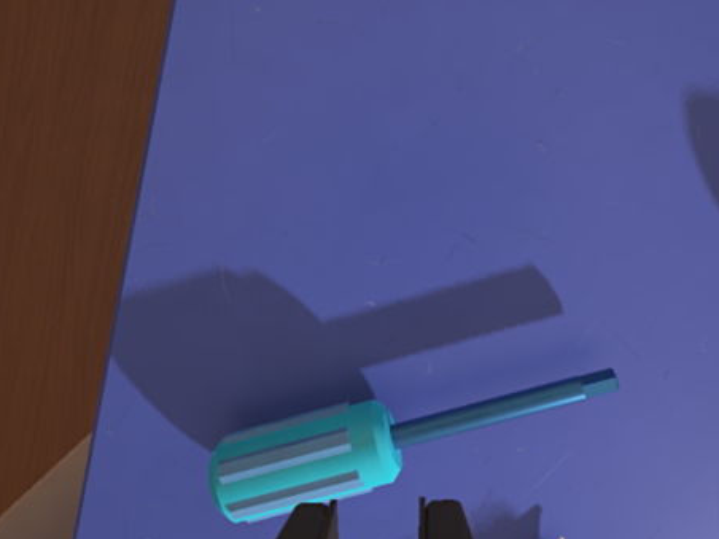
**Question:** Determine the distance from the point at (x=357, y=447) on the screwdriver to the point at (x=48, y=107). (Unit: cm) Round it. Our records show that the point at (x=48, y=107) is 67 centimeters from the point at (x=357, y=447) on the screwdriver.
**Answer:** 67

